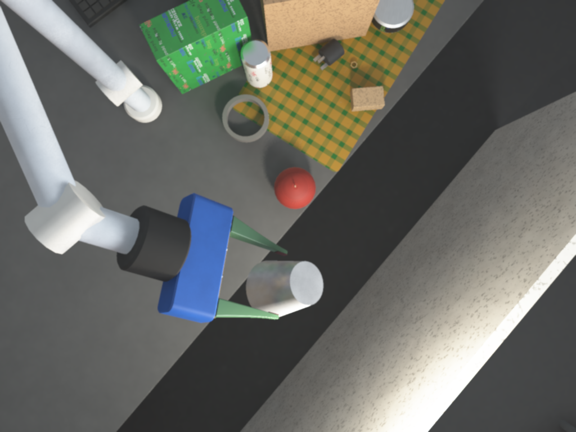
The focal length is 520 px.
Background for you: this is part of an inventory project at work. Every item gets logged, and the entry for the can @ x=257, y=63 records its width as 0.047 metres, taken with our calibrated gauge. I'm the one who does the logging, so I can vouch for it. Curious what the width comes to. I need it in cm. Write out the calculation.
True size = 4.7 cm (as stated)
No estimate is needed, so the answer is 4.7 cm.
